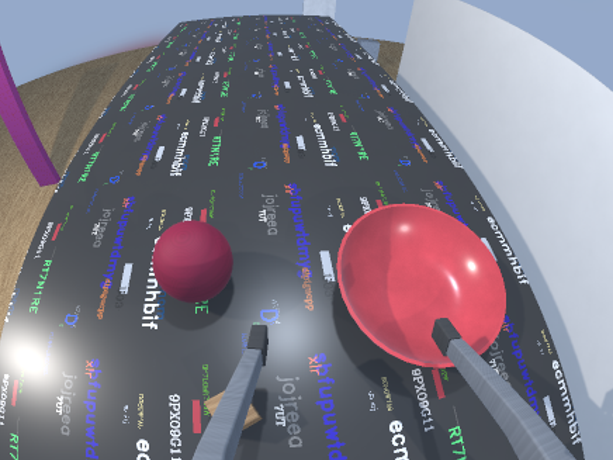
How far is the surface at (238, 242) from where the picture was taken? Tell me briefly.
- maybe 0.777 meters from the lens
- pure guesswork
0.287 meters, roughly.
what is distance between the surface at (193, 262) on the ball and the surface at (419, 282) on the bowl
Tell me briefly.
About 0.2 meters.
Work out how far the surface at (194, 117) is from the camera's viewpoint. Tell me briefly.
That's 0.43 meters.
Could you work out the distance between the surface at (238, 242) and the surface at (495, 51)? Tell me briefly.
0.853 meters or so.
